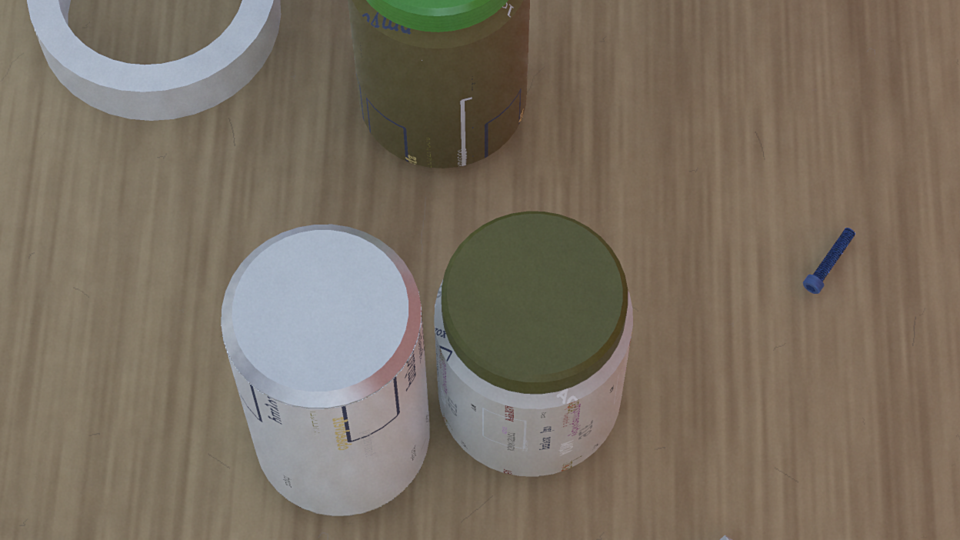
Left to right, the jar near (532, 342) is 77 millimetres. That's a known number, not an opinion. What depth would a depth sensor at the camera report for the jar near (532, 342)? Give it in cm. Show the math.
Real size = 7.7 cm (from the question)
Edge pixels: (435, 343), (629, 343)
Size in pixels = 629 - 435 = 194 px
Focal length: about 2140 px
Distance = focal length * real size / size in pixels = 2140 * 7.7 / 194 = 84.9 cm
